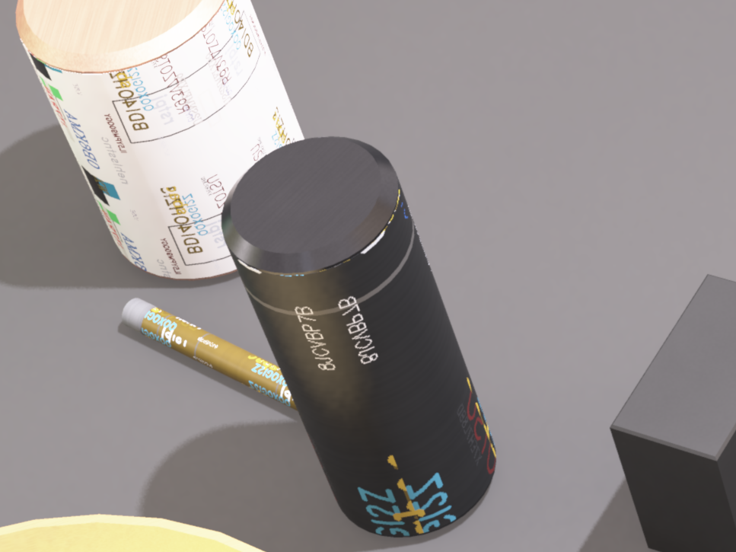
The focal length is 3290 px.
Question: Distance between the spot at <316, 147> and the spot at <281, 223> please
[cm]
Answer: Around 3 centimeters.

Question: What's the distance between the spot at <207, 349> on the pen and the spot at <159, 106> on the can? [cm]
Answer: Estimated: 8.5 centimeters.

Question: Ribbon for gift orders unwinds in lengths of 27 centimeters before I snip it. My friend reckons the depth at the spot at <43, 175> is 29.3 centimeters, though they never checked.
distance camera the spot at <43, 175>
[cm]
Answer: It's roughly 117.7 centimeters from the lens.

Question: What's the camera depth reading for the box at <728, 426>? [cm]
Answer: The camera is 94.3 centimeters from the box at <728, 426>.

